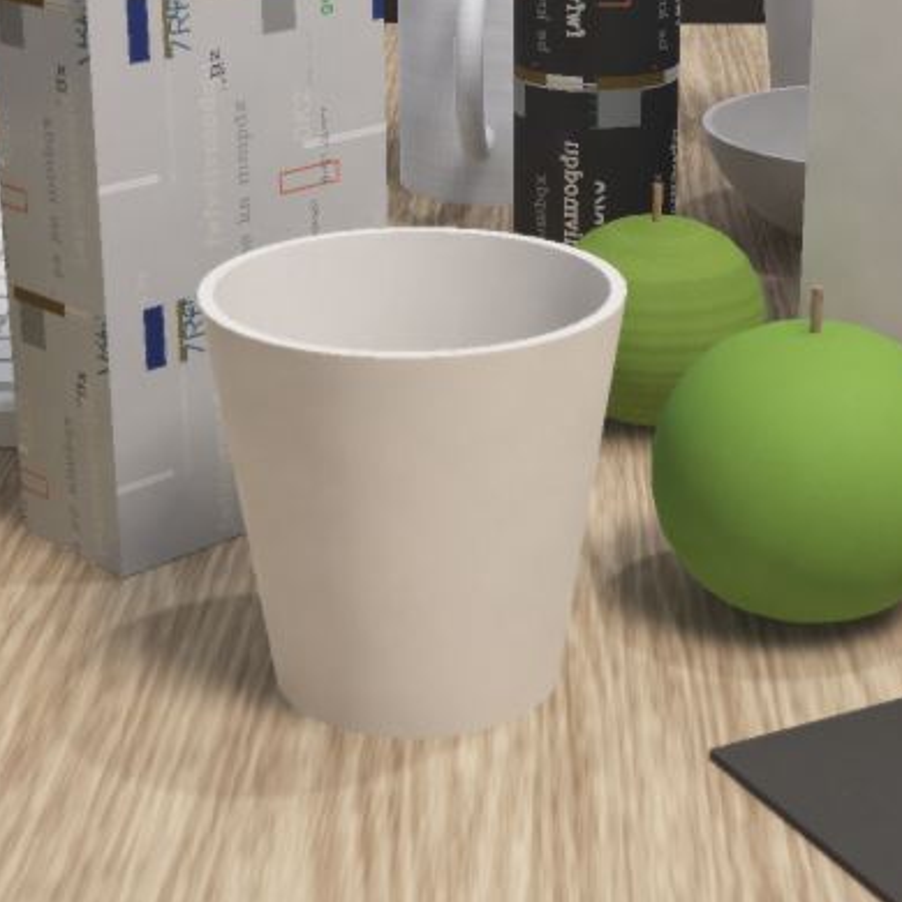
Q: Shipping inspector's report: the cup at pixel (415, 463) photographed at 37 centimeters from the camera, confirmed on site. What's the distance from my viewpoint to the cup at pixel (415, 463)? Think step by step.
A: Depth = 37.0 cm (as stated)
There's nothing to calculate: the depth is 37.0 cm.
